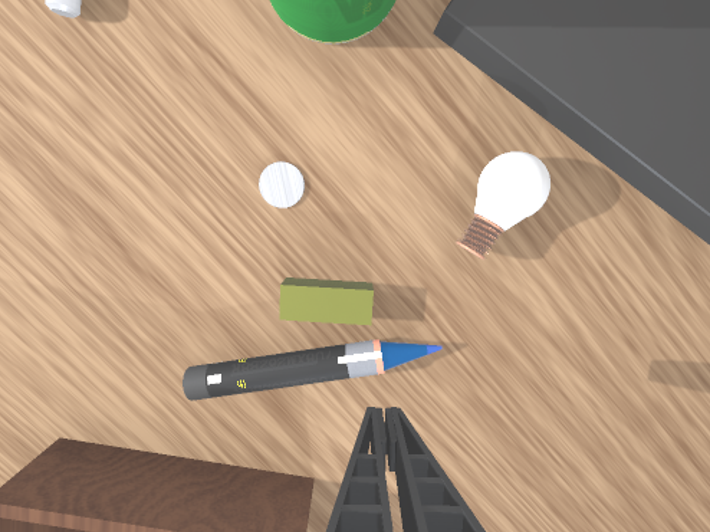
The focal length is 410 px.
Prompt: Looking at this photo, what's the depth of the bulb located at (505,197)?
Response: Roughly 18.6cm.

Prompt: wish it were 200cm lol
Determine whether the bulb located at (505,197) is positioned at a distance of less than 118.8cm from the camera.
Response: Yes

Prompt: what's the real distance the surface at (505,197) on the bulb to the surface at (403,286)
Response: 7cm

